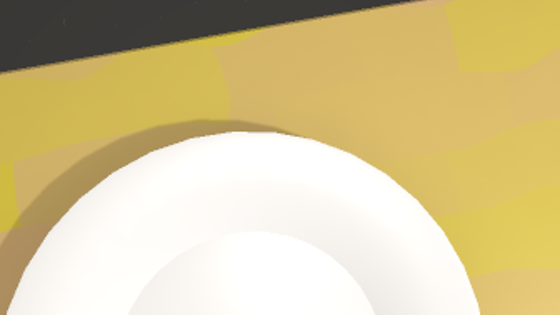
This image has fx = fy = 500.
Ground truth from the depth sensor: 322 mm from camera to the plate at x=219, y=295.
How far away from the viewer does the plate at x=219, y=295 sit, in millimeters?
322 mm, going by the figure you gave.
